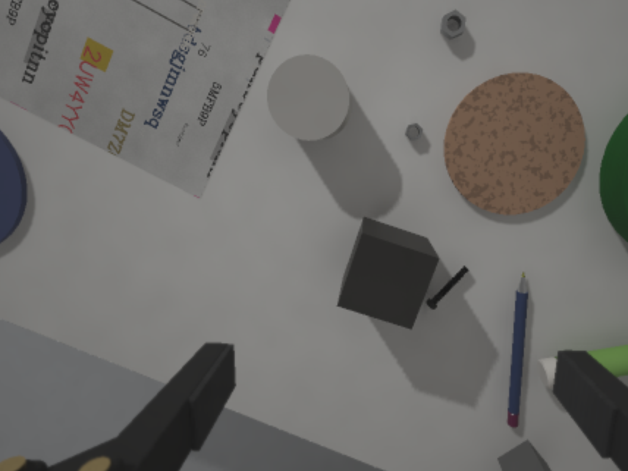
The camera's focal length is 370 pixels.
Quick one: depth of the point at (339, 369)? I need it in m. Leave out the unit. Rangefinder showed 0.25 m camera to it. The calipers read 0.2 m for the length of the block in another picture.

0.25

